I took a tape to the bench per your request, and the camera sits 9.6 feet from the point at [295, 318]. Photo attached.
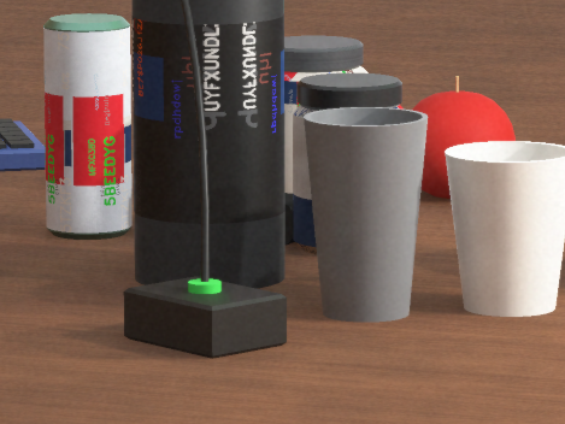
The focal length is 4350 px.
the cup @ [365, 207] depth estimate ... 9.5 feet
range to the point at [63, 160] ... 10.5 feet
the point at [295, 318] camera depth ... 9.6 feet
